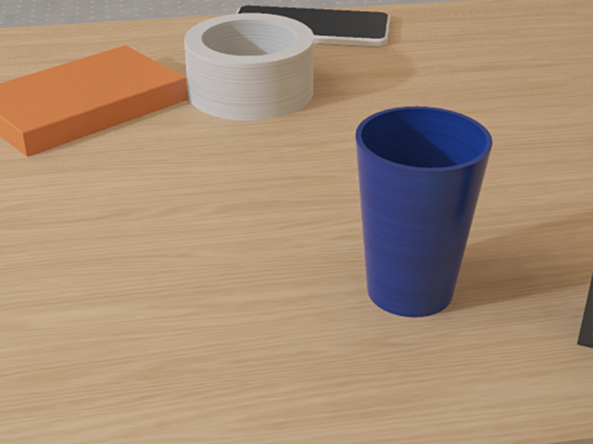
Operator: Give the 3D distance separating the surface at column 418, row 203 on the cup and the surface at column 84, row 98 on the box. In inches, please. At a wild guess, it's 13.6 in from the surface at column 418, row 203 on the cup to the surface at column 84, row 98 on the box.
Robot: 13.2
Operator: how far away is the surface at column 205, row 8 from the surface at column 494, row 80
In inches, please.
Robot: 90.4
